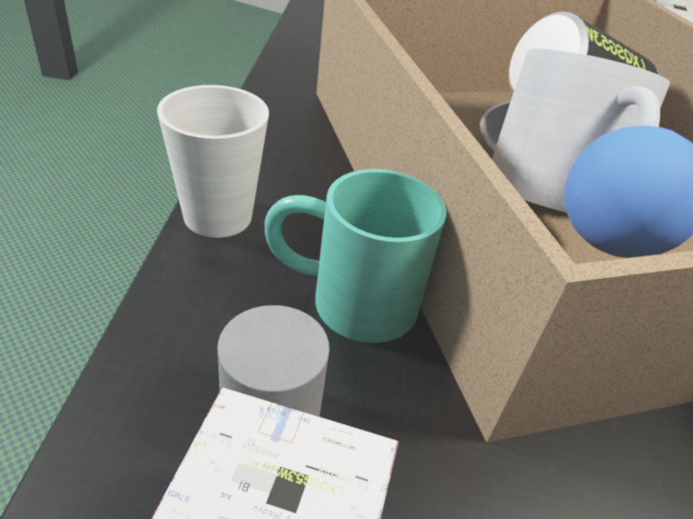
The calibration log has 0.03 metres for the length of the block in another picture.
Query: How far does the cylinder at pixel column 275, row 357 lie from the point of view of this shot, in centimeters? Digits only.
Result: 26.8
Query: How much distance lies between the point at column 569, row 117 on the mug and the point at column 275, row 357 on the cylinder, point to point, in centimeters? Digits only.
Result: 22.8
